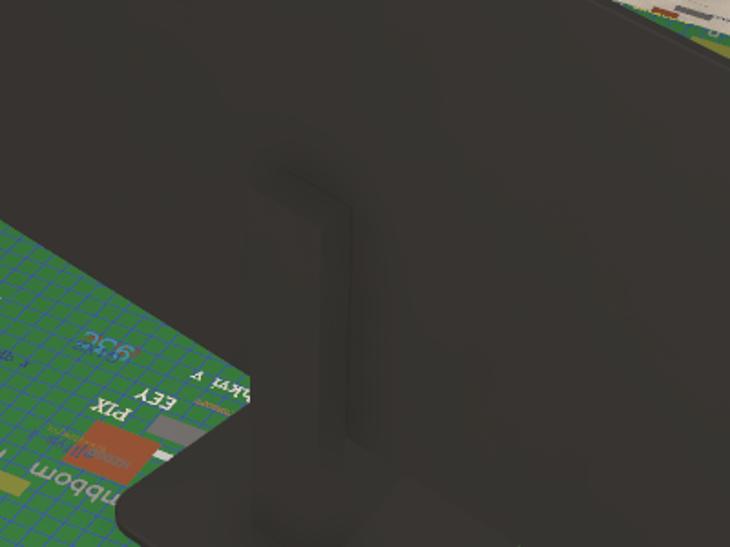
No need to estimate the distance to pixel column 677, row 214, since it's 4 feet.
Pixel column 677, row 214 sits 4 feet from the camera.
